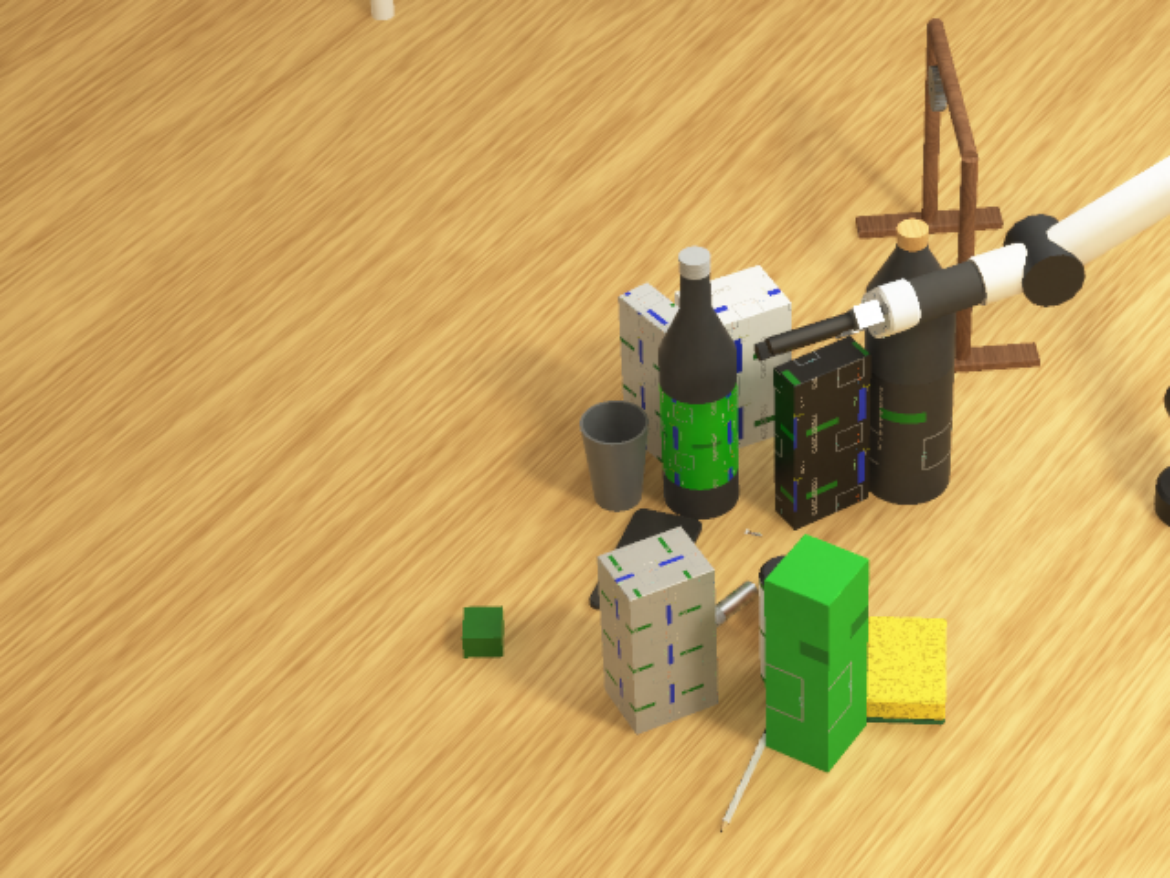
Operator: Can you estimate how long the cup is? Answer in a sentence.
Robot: The longest visible dimension of the cup is 0.11 m.
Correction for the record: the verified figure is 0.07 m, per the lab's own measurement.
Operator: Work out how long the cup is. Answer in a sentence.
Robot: The span of the cup along its longest direction is 0.07 m.
